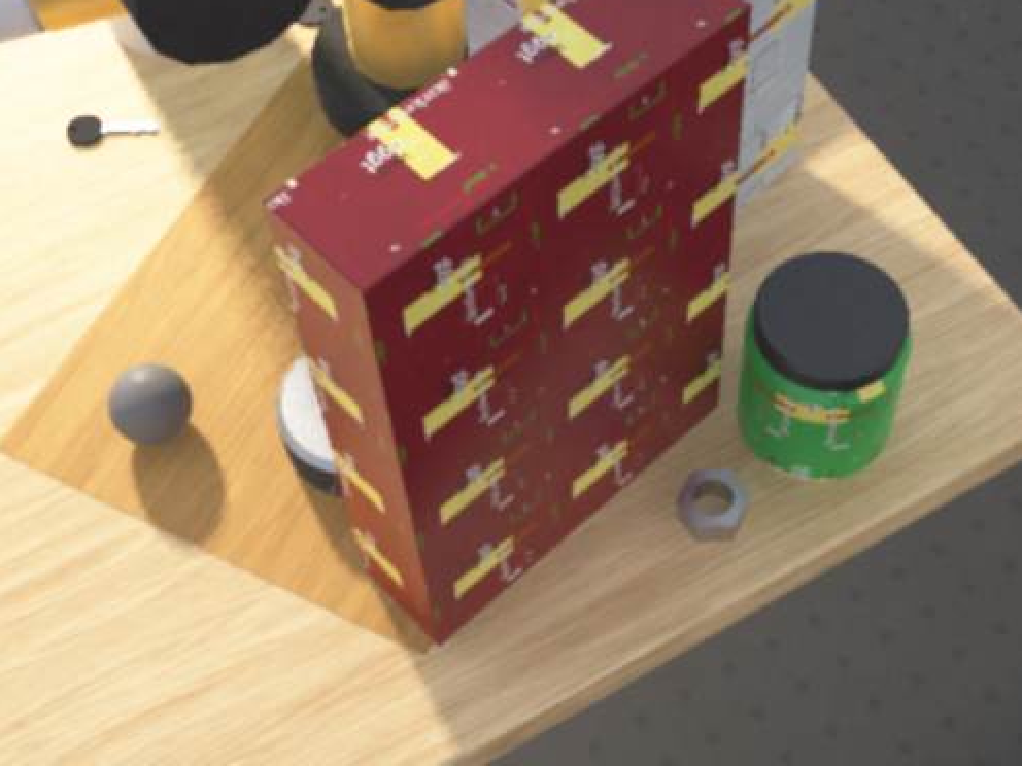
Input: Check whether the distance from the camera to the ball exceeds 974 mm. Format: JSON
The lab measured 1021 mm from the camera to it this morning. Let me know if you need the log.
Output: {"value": true}
